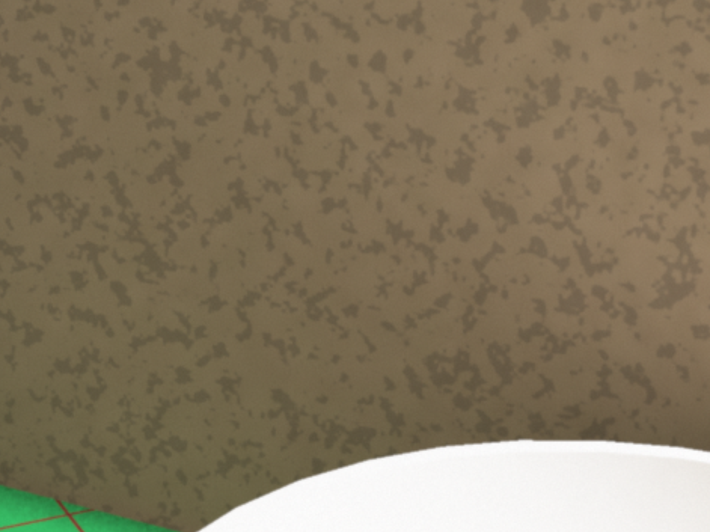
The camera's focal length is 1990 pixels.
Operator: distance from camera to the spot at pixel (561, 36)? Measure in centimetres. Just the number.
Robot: 29
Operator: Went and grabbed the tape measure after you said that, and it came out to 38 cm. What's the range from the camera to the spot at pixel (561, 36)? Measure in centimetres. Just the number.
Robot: 38
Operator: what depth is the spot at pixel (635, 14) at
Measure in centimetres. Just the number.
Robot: 37
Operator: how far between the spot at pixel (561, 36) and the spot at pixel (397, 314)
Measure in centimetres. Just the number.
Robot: 7
